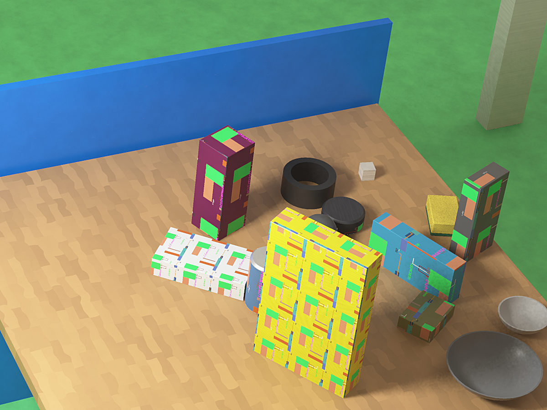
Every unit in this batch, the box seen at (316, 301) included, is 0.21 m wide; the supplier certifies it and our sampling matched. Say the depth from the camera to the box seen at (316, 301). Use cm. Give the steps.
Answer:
Real size = 21.0 cm (given)
Edge pixels: (261, 292), (371, 313)
Size in pixels = sqrt((371 - 261)**2 + (313 - 292)**2) = 112 px
Focal length ~ 1720 px
Distance from the camera = focal length * real size / size in pixels = 1720 * 21.0 / 112 = 322.5 cm
